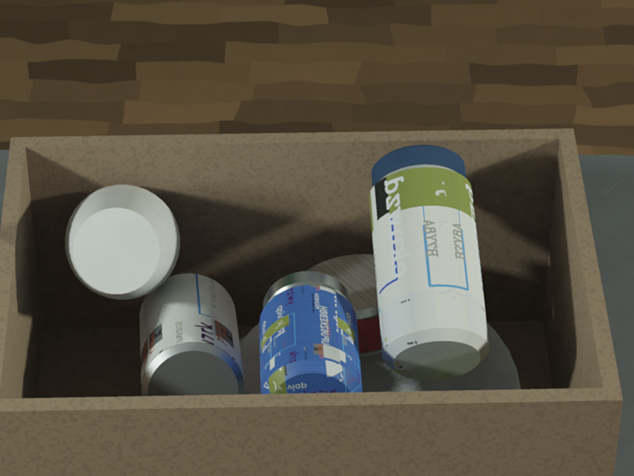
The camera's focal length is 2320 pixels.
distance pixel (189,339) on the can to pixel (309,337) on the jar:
0.3 ft.
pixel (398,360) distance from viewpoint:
4.8 ft.
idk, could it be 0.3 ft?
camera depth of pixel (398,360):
4.8 ft.
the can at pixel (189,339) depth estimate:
4.8 ft.
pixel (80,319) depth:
5.4 ft.
